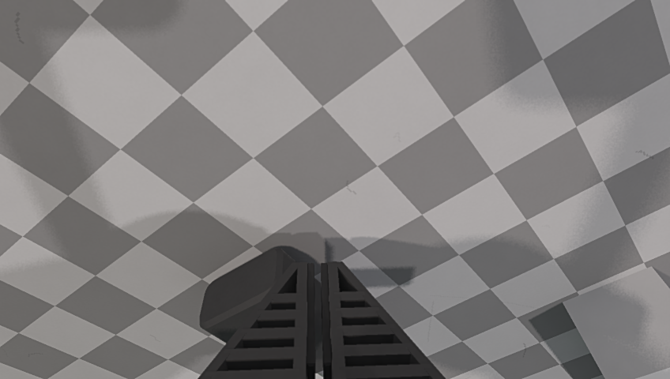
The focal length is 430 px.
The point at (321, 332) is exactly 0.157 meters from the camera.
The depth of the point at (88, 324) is 0.182 meters.
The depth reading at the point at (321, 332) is 0.157 meters.
